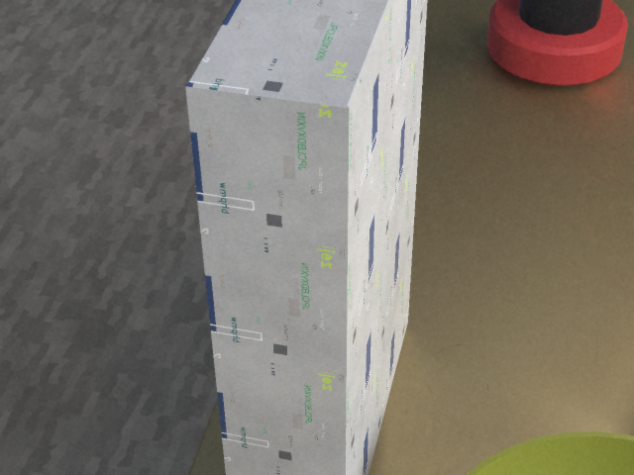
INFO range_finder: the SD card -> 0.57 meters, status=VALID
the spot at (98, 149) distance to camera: 2.4 meters
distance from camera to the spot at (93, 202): 2.27 meters
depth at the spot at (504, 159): 0.85 meters
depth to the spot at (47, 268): 2.13 meters
